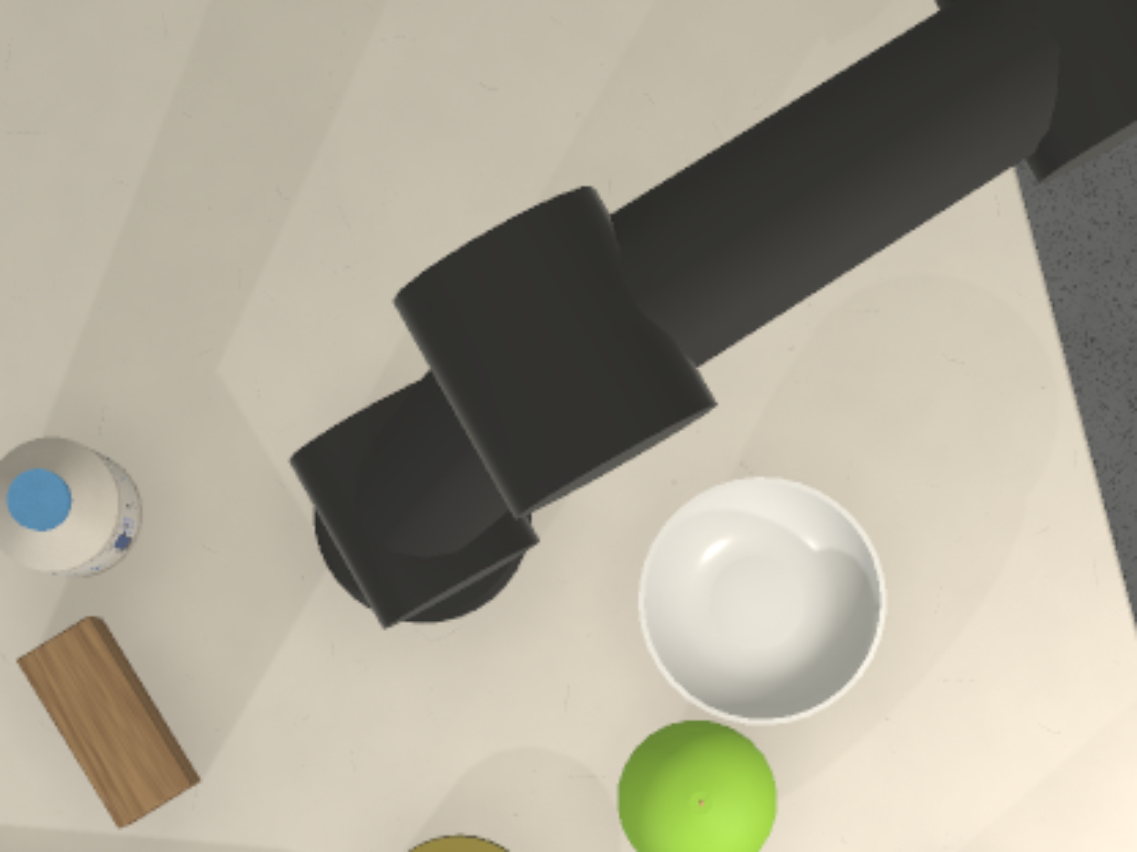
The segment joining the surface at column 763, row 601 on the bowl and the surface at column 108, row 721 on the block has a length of 0.35 meters.
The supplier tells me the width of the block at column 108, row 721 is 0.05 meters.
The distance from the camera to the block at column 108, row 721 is 1.72 meters.
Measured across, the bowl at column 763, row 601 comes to 0.14 meters.
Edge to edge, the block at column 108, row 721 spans 0.05 meters.
